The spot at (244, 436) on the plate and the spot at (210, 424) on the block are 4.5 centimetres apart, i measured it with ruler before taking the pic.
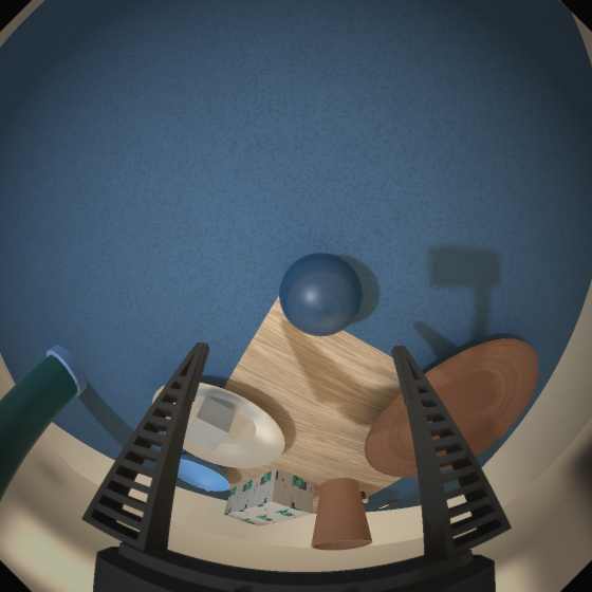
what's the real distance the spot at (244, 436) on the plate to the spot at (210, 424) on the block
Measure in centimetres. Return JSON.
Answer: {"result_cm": 4.5}
